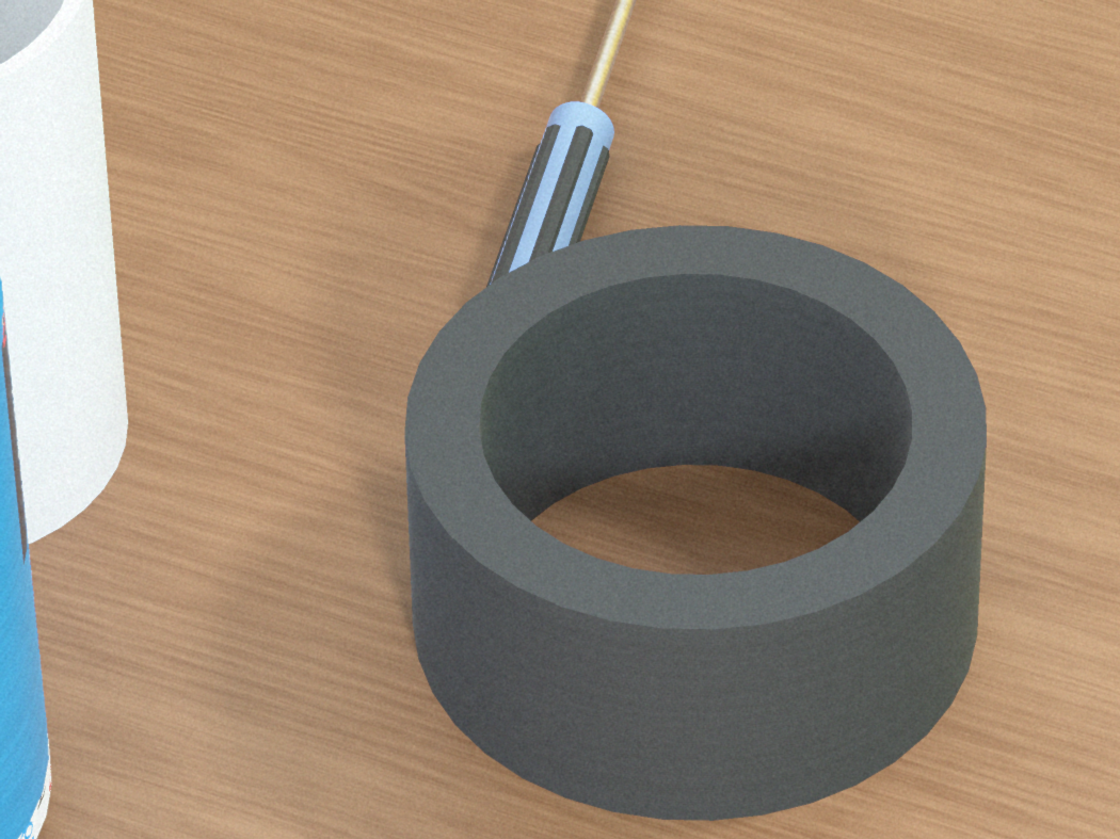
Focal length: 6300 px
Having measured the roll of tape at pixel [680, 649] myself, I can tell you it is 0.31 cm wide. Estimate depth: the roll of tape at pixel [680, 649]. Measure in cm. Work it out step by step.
0.31 cm can't be right, so I'll go by the picture.
True size ≈ 10.0 cm
Edges: (409, 522), (981, 522)
Apparent size = 981 − 409 = 572 px
Depth = focal length × true size / apparent size = 6300 × 10.0 / 572 = 110.1 cm
